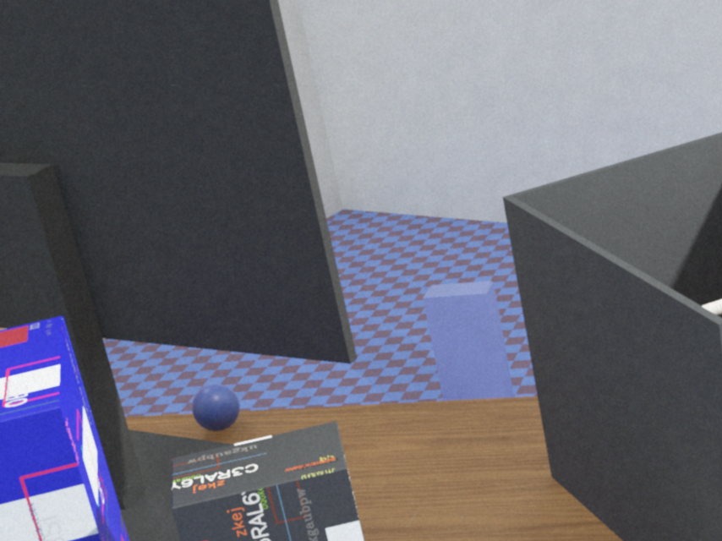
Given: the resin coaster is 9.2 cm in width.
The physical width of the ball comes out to 4 cm.
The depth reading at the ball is 142 cm.
